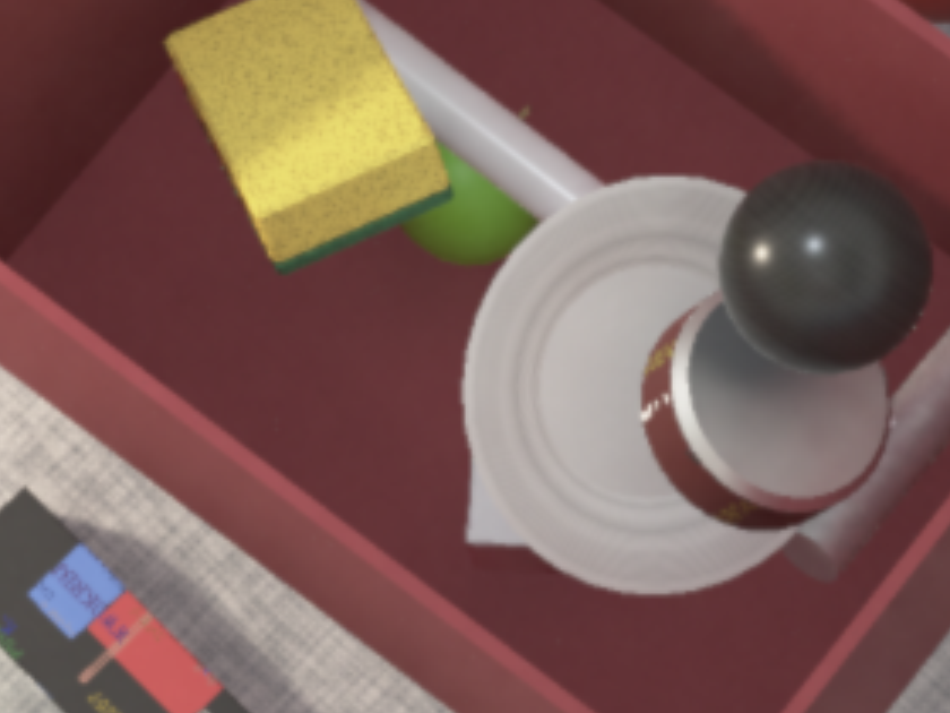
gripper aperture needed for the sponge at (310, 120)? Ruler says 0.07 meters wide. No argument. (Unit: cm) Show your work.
True size ≈ 7.0 cm (your figure)
There's nothing to calculate: the width is 7.0 cm.
